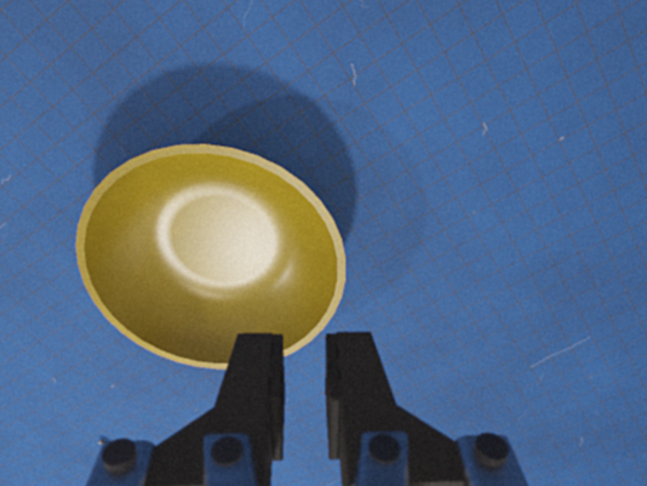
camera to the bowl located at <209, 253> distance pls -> Around 21.4 centimetres.
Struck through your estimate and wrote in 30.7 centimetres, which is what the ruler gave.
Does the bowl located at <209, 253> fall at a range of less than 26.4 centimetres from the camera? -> No.
